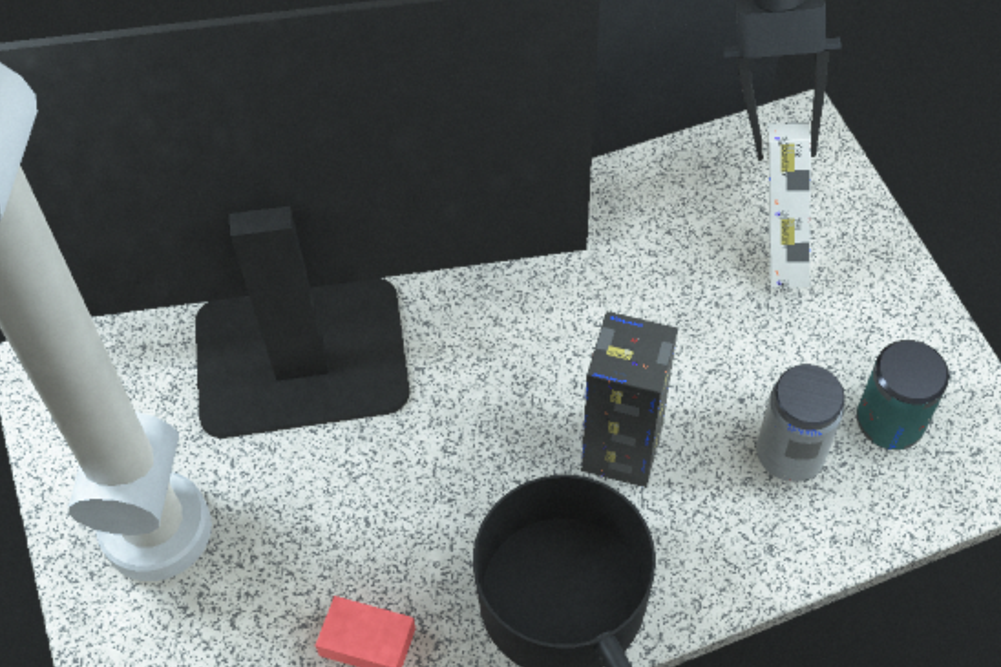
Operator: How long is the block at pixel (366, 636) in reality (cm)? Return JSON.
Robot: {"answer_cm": 8}
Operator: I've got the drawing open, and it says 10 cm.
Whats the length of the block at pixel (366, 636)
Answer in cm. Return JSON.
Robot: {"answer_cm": 10}
